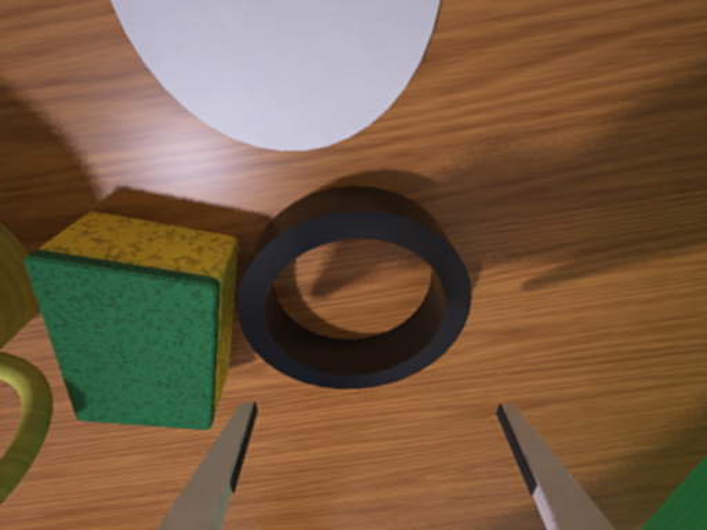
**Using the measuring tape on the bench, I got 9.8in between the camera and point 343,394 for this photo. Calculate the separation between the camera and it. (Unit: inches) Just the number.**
9.8

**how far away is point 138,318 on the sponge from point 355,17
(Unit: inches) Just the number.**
5.7

